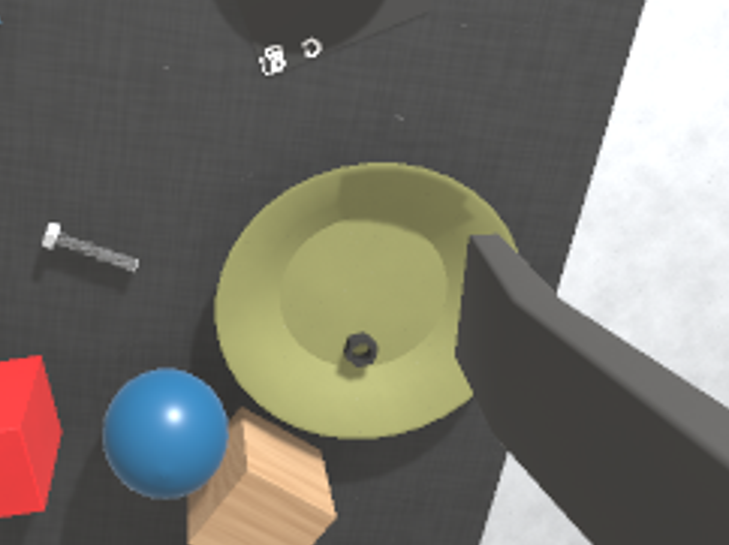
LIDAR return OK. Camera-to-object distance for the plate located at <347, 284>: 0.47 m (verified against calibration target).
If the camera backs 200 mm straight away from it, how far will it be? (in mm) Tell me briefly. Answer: It works out to 670 mm.
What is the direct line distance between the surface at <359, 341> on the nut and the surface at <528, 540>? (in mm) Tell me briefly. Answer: 1359 mm
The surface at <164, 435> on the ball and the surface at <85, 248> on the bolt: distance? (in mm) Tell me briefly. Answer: I get 102 mm.
